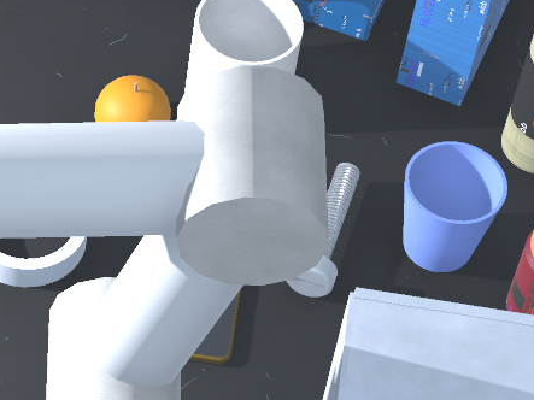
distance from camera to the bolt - 1.95 metres
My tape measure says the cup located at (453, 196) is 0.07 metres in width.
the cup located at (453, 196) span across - 0.07 metres
